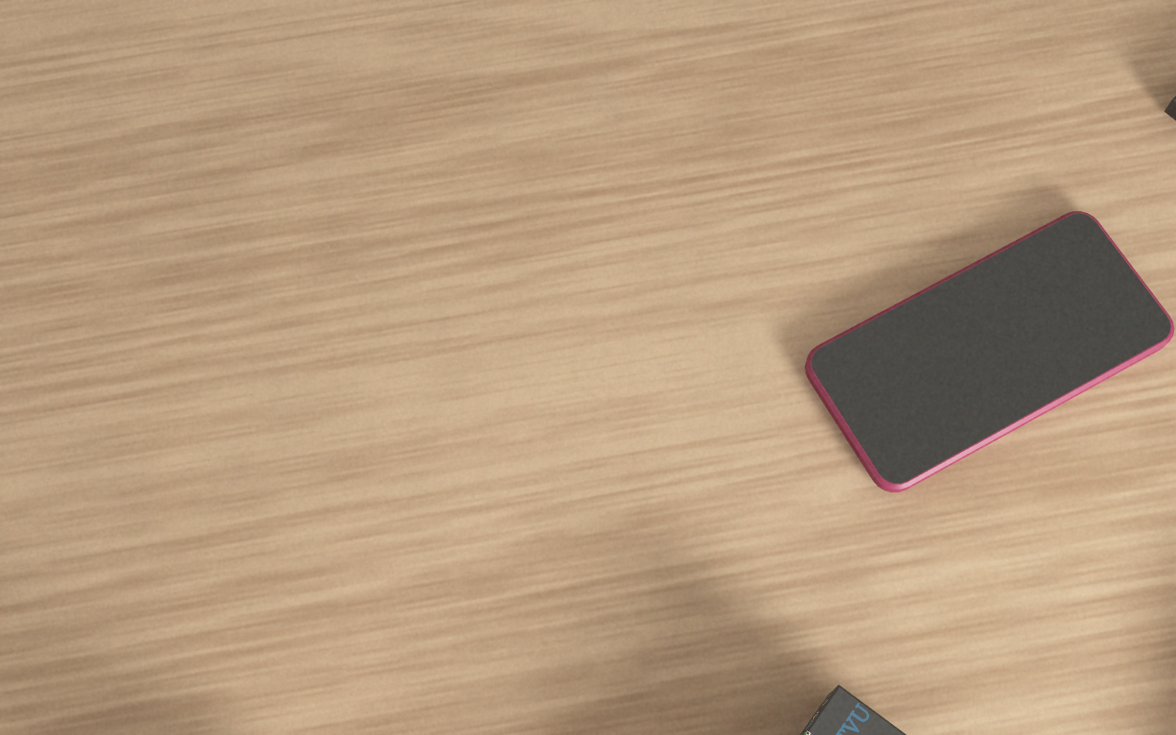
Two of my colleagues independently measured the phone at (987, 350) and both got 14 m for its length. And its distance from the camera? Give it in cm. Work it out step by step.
14 m can't be right, so I'll go by the picture.
Actual span ≈ 14.3 cm
Opposite edges: (840, 429), (1133, 268)
Apparent span = √((1133 − 840)² + (429 − 268)²) = 334 px
Focal length ≈ 1350 px
Depth = focal length × actual span / apparent span = 1350 × 14.3 / 334 = 57.8 cm
